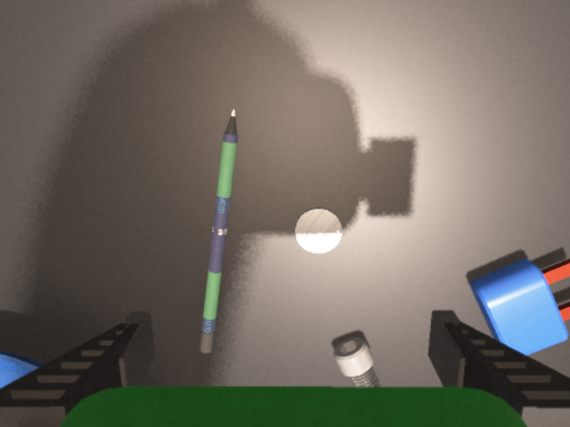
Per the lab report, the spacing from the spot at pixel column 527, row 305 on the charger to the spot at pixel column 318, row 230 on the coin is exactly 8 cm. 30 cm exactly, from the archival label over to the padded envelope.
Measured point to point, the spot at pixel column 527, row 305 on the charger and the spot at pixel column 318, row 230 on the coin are 8 cm apart.
